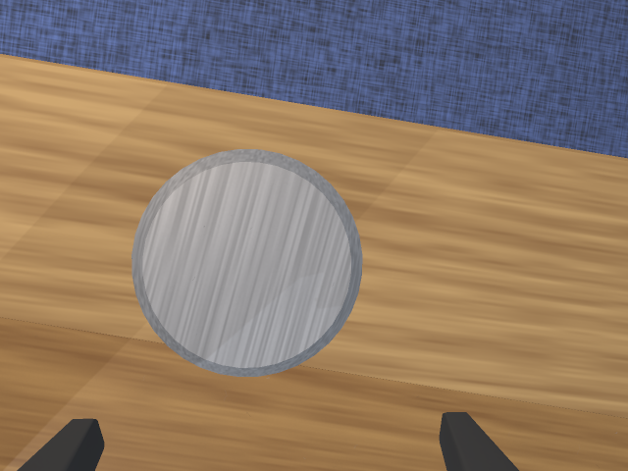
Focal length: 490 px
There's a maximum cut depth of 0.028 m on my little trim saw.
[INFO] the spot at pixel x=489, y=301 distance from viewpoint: 0.272 m.
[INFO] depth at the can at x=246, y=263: 0.137 m.
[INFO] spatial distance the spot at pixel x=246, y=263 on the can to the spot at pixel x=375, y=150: 0.145 m.
